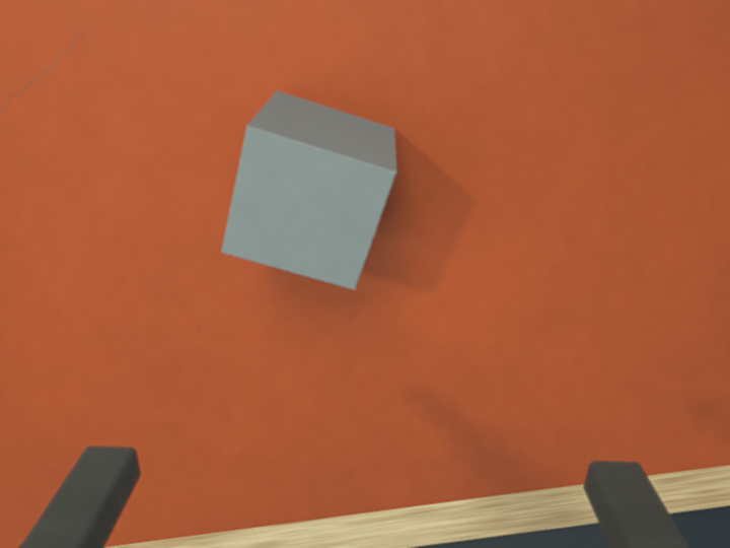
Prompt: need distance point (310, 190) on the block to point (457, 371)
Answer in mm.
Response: 129 mm

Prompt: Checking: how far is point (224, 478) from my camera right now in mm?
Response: 294 mm

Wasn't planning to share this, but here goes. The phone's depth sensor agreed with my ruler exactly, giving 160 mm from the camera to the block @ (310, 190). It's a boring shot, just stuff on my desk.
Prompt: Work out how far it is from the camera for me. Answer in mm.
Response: 160 mm

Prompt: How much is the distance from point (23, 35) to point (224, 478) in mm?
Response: 219 mm

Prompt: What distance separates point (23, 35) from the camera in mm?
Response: 188 mm

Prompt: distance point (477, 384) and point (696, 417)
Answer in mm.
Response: 105 mm

